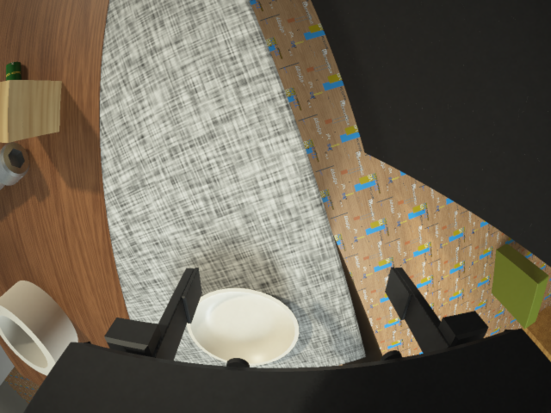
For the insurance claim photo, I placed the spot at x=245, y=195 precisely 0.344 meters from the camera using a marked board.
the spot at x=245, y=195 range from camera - 0.344 meters
